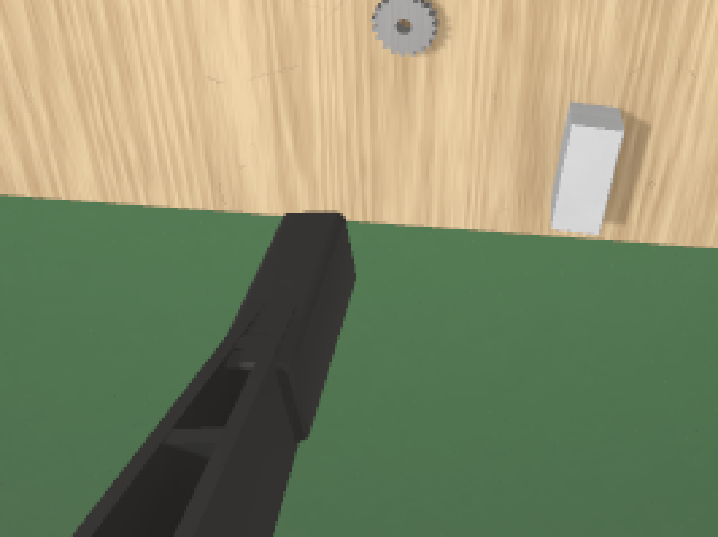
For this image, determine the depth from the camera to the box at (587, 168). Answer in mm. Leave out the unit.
368

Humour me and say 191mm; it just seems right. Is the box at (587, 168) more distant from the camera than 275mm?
yes

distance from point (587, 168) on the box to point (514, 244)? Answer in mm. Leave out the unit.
1202

